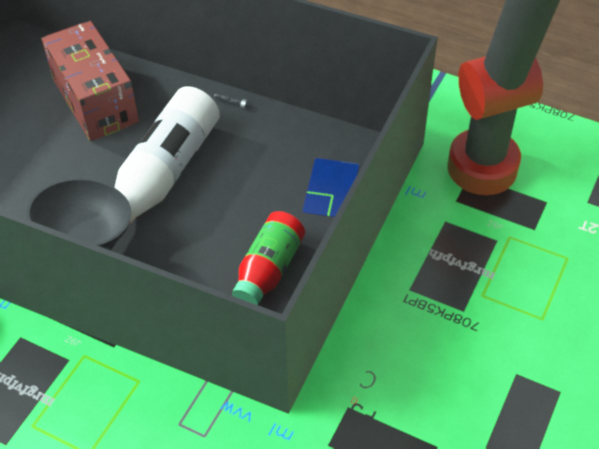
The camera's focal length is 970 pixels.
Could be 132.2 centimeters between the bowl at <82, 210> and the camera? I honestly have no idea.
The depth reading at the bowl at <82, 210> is 105.7 centimeters.
